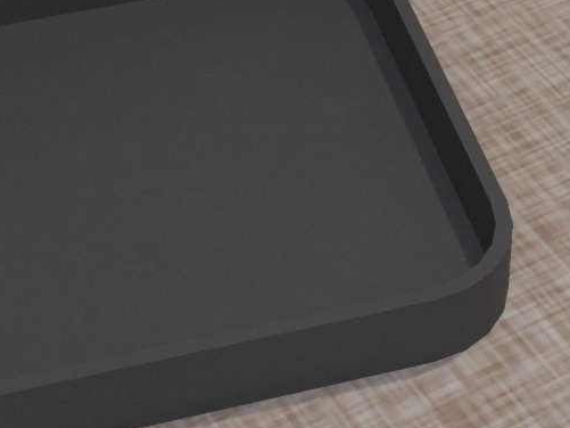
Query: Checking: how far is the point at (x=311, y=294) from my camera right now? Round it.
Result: 73 cm.
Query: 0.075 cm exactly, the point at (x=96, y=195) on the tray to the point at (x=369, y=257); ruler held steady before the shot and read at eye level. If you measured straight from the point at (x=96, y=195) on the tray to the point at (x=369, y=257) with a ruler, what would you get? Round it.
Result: Roughly 12 cm. The 0.075 cm figure must have the wrong number or unit.
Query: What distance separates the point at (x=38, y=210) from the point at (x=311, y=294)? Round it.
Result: Somewhere around 12 cm.
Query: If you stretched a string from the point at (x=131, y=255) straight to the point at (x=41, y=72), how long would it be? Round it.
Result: Approximately 13 cm.
